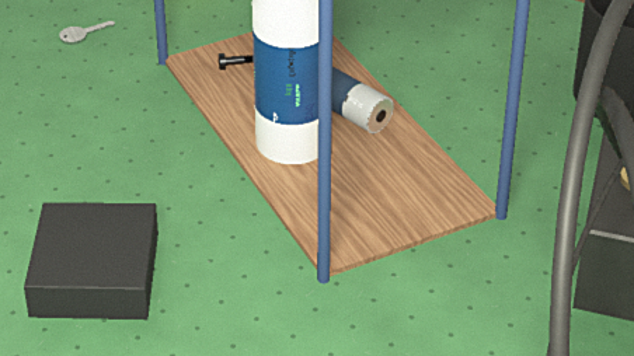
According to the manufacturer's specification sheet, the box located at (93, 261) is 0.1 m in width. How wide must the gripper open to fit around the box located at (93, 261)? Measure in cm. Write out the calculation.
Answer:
Actual size = 10.0 cm, as given
Answer: 10.0 cm
